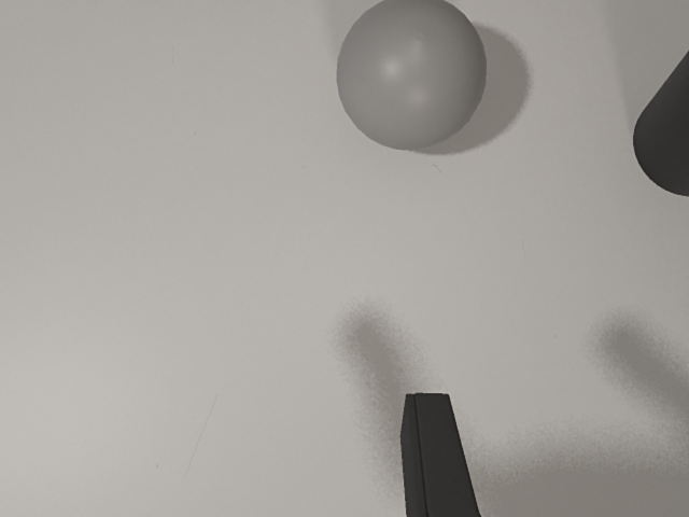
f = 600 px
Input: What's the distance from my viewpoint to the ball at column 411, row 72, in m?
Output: ~0.238 m.
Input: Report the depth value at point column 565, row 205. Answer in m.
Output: ~0.296 m.
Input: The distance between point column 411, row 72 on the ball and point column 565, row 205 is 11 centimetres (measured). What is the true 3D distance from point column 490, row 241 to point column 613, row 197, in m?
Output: ~0.065 m.
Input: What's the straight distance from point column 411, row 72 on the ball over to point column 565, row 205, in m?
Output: 0.11 m.
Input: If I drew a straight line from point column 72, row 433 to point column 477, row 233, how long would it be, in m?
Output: ~0.212 m.
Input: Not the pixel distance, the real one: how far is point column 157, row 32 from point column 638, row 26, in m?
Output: ~0.246 m.
